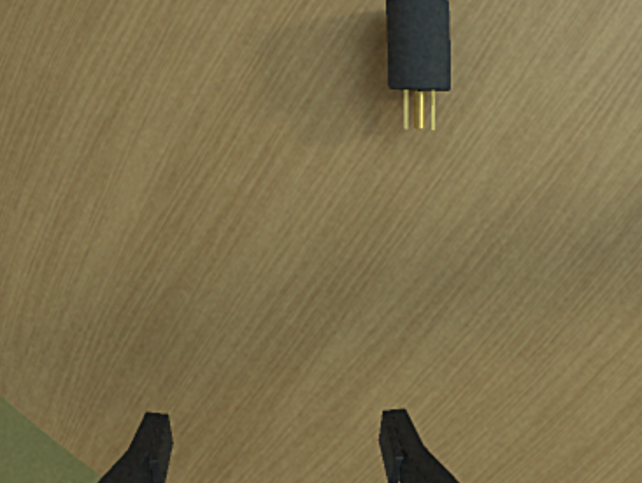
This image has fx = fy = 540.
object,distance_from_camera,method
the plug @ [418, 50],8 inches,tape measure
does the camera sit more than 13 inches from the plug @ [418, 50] no
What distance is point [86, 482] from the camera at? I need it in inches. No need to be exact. 45 inches
